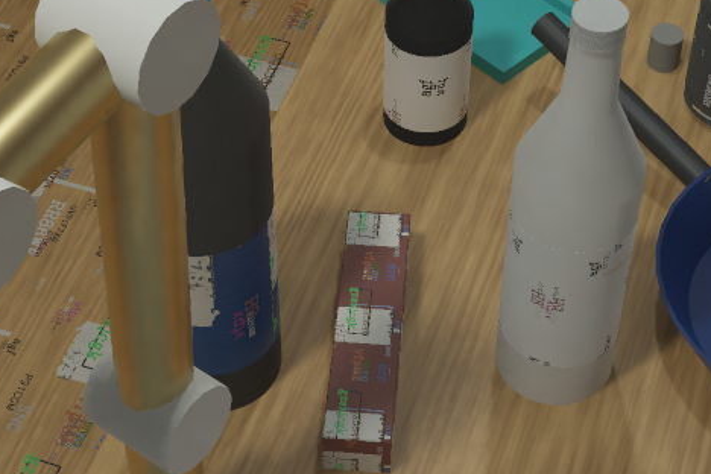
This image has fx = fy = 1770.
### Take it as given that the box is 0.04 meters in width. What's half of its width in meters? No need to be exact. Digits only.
0.02

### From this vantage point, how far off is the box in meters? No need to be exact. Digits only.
1.09

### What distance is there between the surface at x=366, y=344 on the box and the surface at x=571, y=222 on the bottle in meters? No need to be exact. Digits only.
0.18

